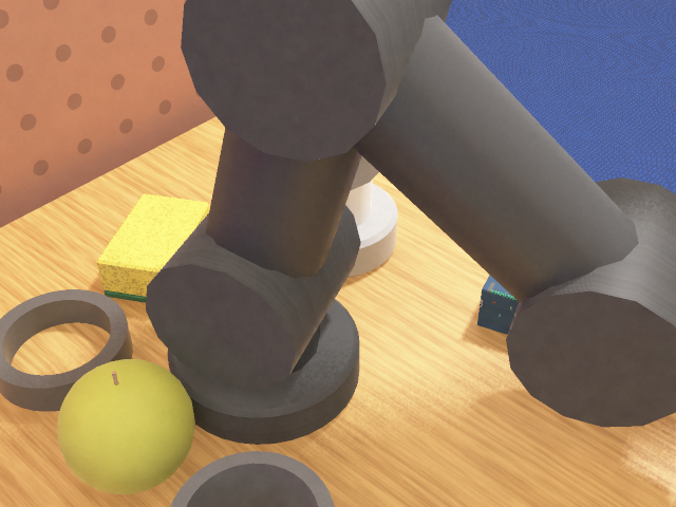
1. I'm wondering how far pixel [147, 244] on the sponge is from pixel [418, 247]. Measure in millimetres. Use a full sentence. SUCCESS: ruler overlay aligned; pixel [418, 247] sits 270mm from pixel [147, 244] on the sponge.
Taking depth into account, pixel [147, 244] on the sponge and pixel [418, 247] are 270mm apart.
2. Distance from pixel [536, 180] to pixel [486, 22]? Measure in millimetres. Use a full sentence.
The vector from pixel [486, 22] to pixel [536, 180] has a length of 3365mm.
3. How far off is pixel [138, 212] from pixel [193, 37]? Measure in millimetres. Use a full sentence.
The vector from pixel [193, 37] to pixel [138, 212] has a length of 402mm.
